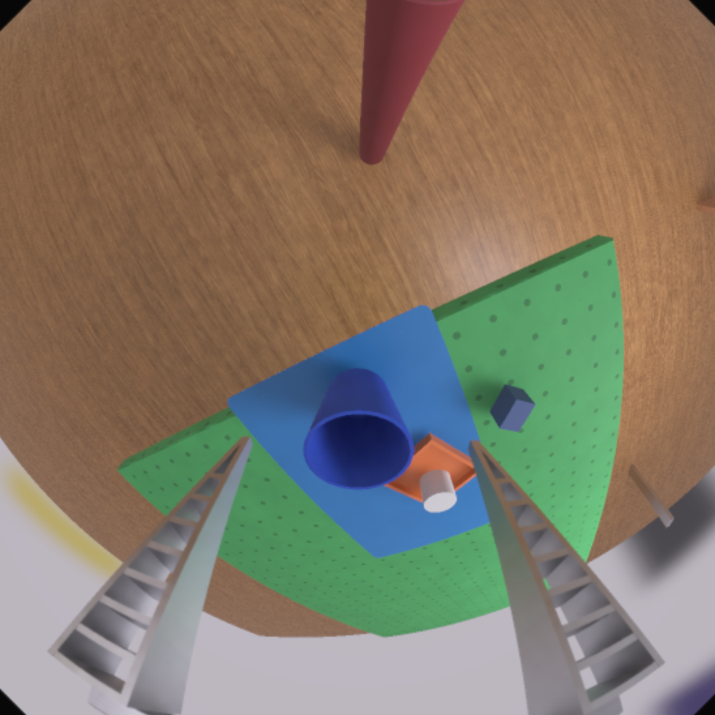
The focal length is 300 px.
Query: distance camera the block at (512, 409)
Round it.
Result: ~27 centimetres.
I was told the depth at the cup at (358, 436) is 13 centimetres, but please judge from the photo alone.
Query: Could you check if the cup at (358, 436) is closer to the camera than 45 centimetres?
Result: Yes.
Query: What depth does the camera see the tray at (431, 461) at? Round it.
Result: ~33 centimetres.
